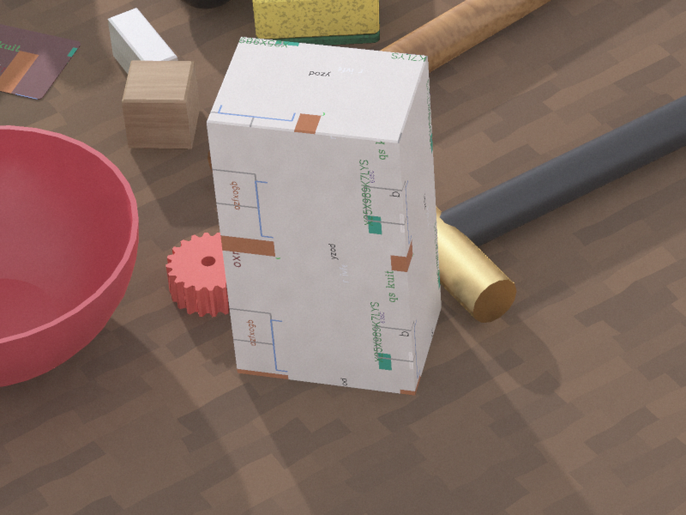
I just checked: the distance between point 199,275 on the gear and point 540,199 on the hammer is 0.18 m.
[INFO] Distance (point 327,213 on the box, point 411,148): 0.05 m
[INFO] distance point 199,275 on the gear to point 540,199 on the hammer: 0.18 m
